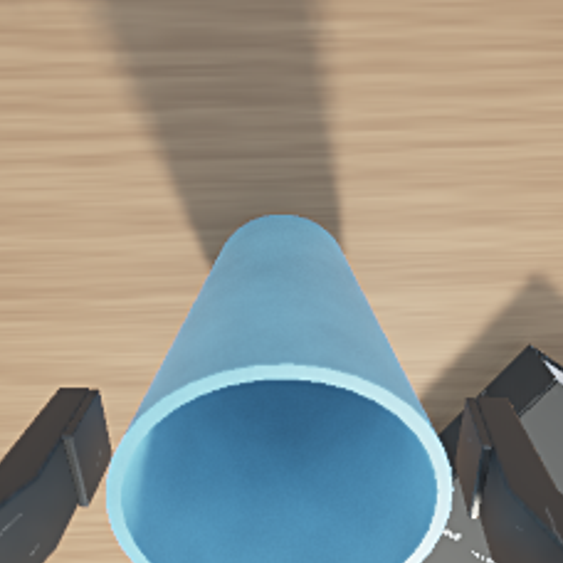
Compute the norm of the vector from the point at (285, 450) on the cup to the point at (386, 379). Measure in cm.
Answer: 7 cm
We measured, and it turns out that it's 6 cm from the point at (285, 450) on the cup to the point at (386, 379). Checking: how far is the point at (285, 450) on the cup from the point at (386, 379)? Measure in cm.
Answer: 6 cm
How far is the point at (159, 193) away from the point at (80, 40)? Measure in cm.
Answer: 4 cm
